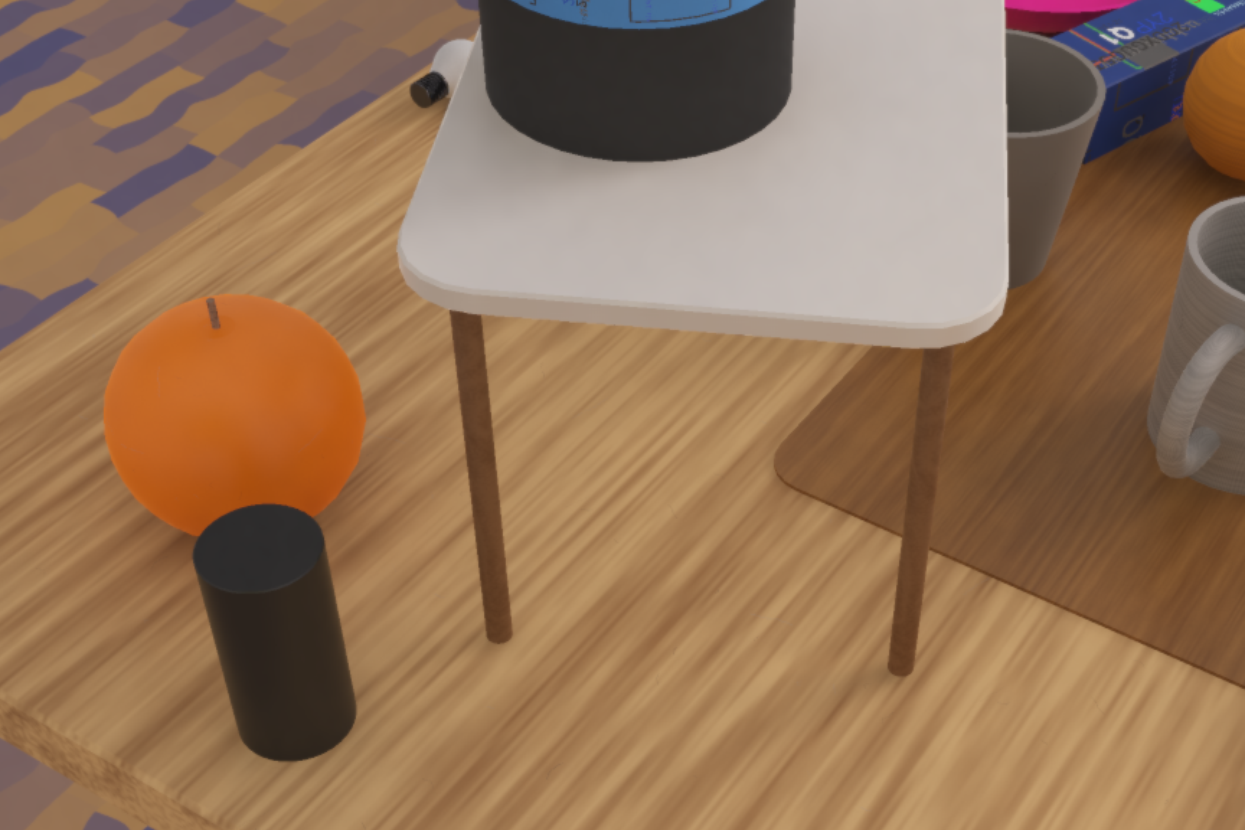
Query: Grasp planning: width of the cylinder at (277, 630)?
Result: It measures about 3.4 centimeters.
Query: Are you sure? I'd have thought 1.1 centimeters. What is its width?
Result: 3.4 centimeters, roughly.
